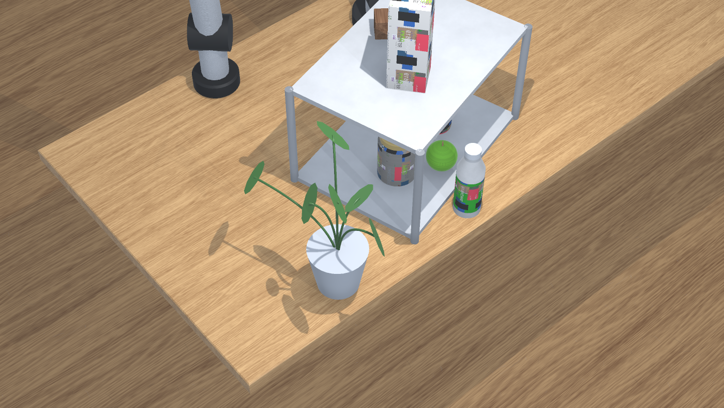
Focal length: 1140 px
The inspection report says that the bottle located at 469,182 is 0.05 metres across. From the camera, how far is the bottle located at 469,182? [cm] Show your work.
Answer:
Real size = 5.0 cm (as stated)
Opposite edges: (455, 179), (483, 182)
Size in the image = √((483 - 455)² + (182 - 179)²) = 28 px
Distance = focal length × real size / size in the image = 1140 × 5.0 / 28 = 203.6 cm
